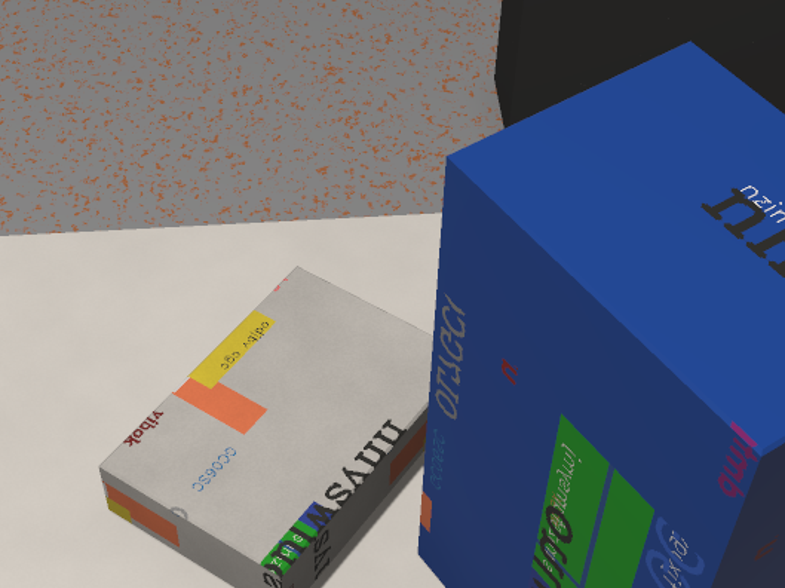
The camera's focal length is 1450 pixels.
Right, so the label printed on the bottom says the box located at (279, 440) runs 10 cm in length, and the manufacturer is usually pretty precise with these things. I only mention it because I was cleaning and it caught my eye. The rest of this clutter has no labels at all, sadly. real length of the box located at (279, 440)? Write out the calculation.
Physical span ≈ 10.0 cm (given)
There's nothing to calculate: the length is 10.0 cm.
